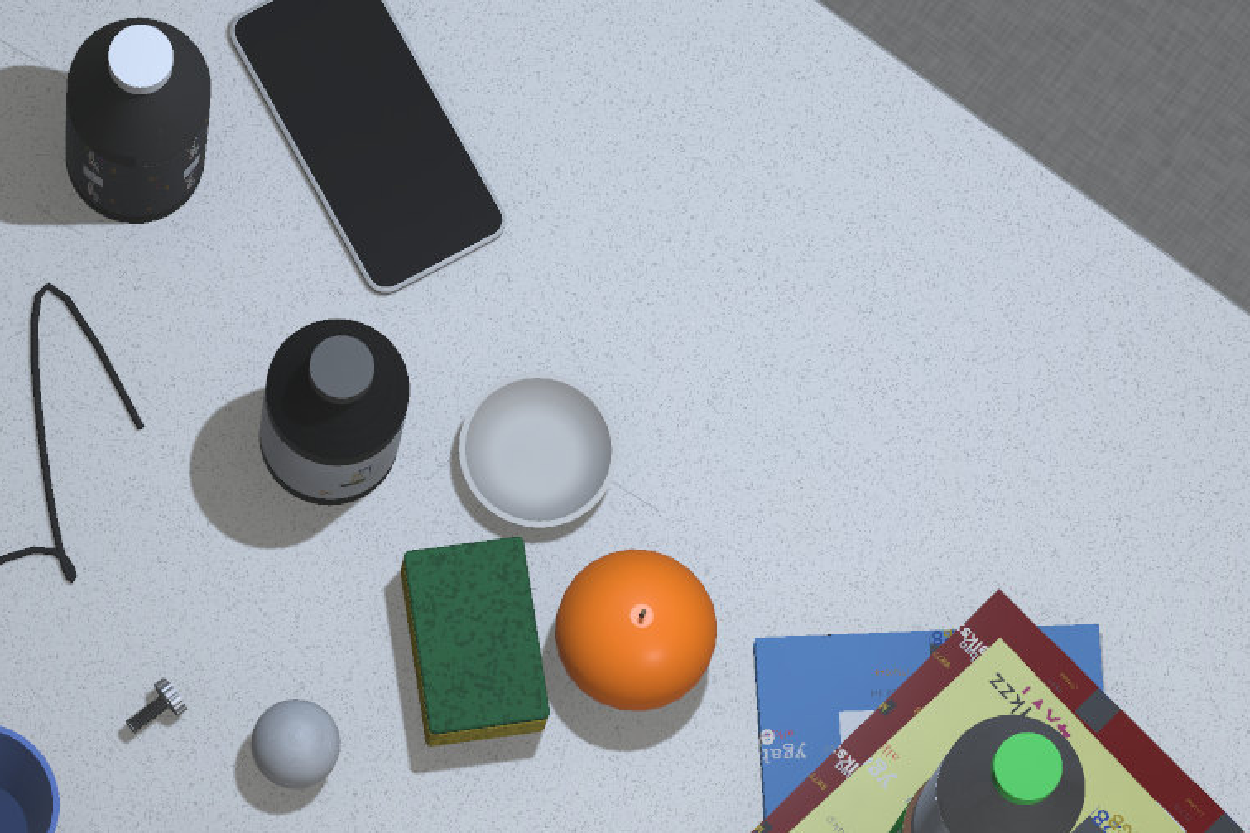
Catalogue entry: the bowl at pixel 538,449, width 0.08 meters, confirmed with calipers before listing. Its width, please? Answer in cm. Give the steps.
Actual size ≈ 8.0 cm (your figure)
There's nothing to calculate: the width is 8.0 cm.
